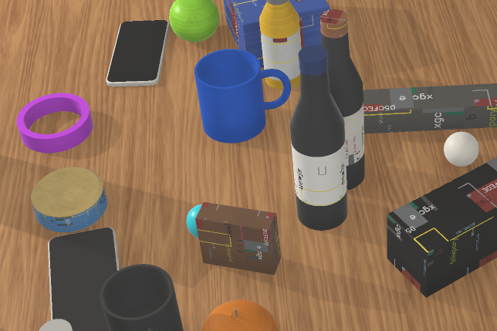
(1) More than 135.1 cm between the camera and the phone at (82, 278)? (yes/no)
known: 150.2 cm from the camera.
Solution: Yes
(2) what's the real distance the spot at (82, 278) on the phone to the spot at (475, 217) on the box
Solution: About 58.9 cm
